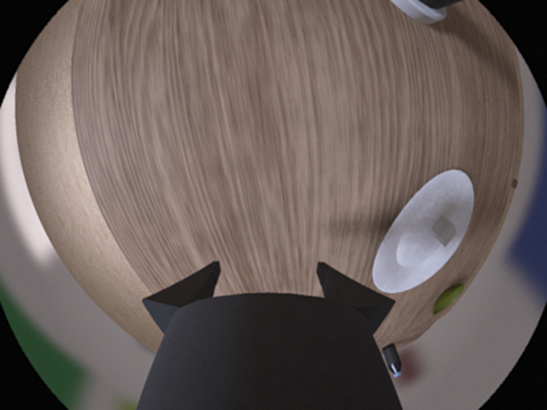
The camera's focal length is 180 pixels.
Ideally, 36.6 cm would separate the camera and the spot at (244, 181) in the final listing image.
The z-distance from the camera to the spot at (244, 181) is 14.3 cm.
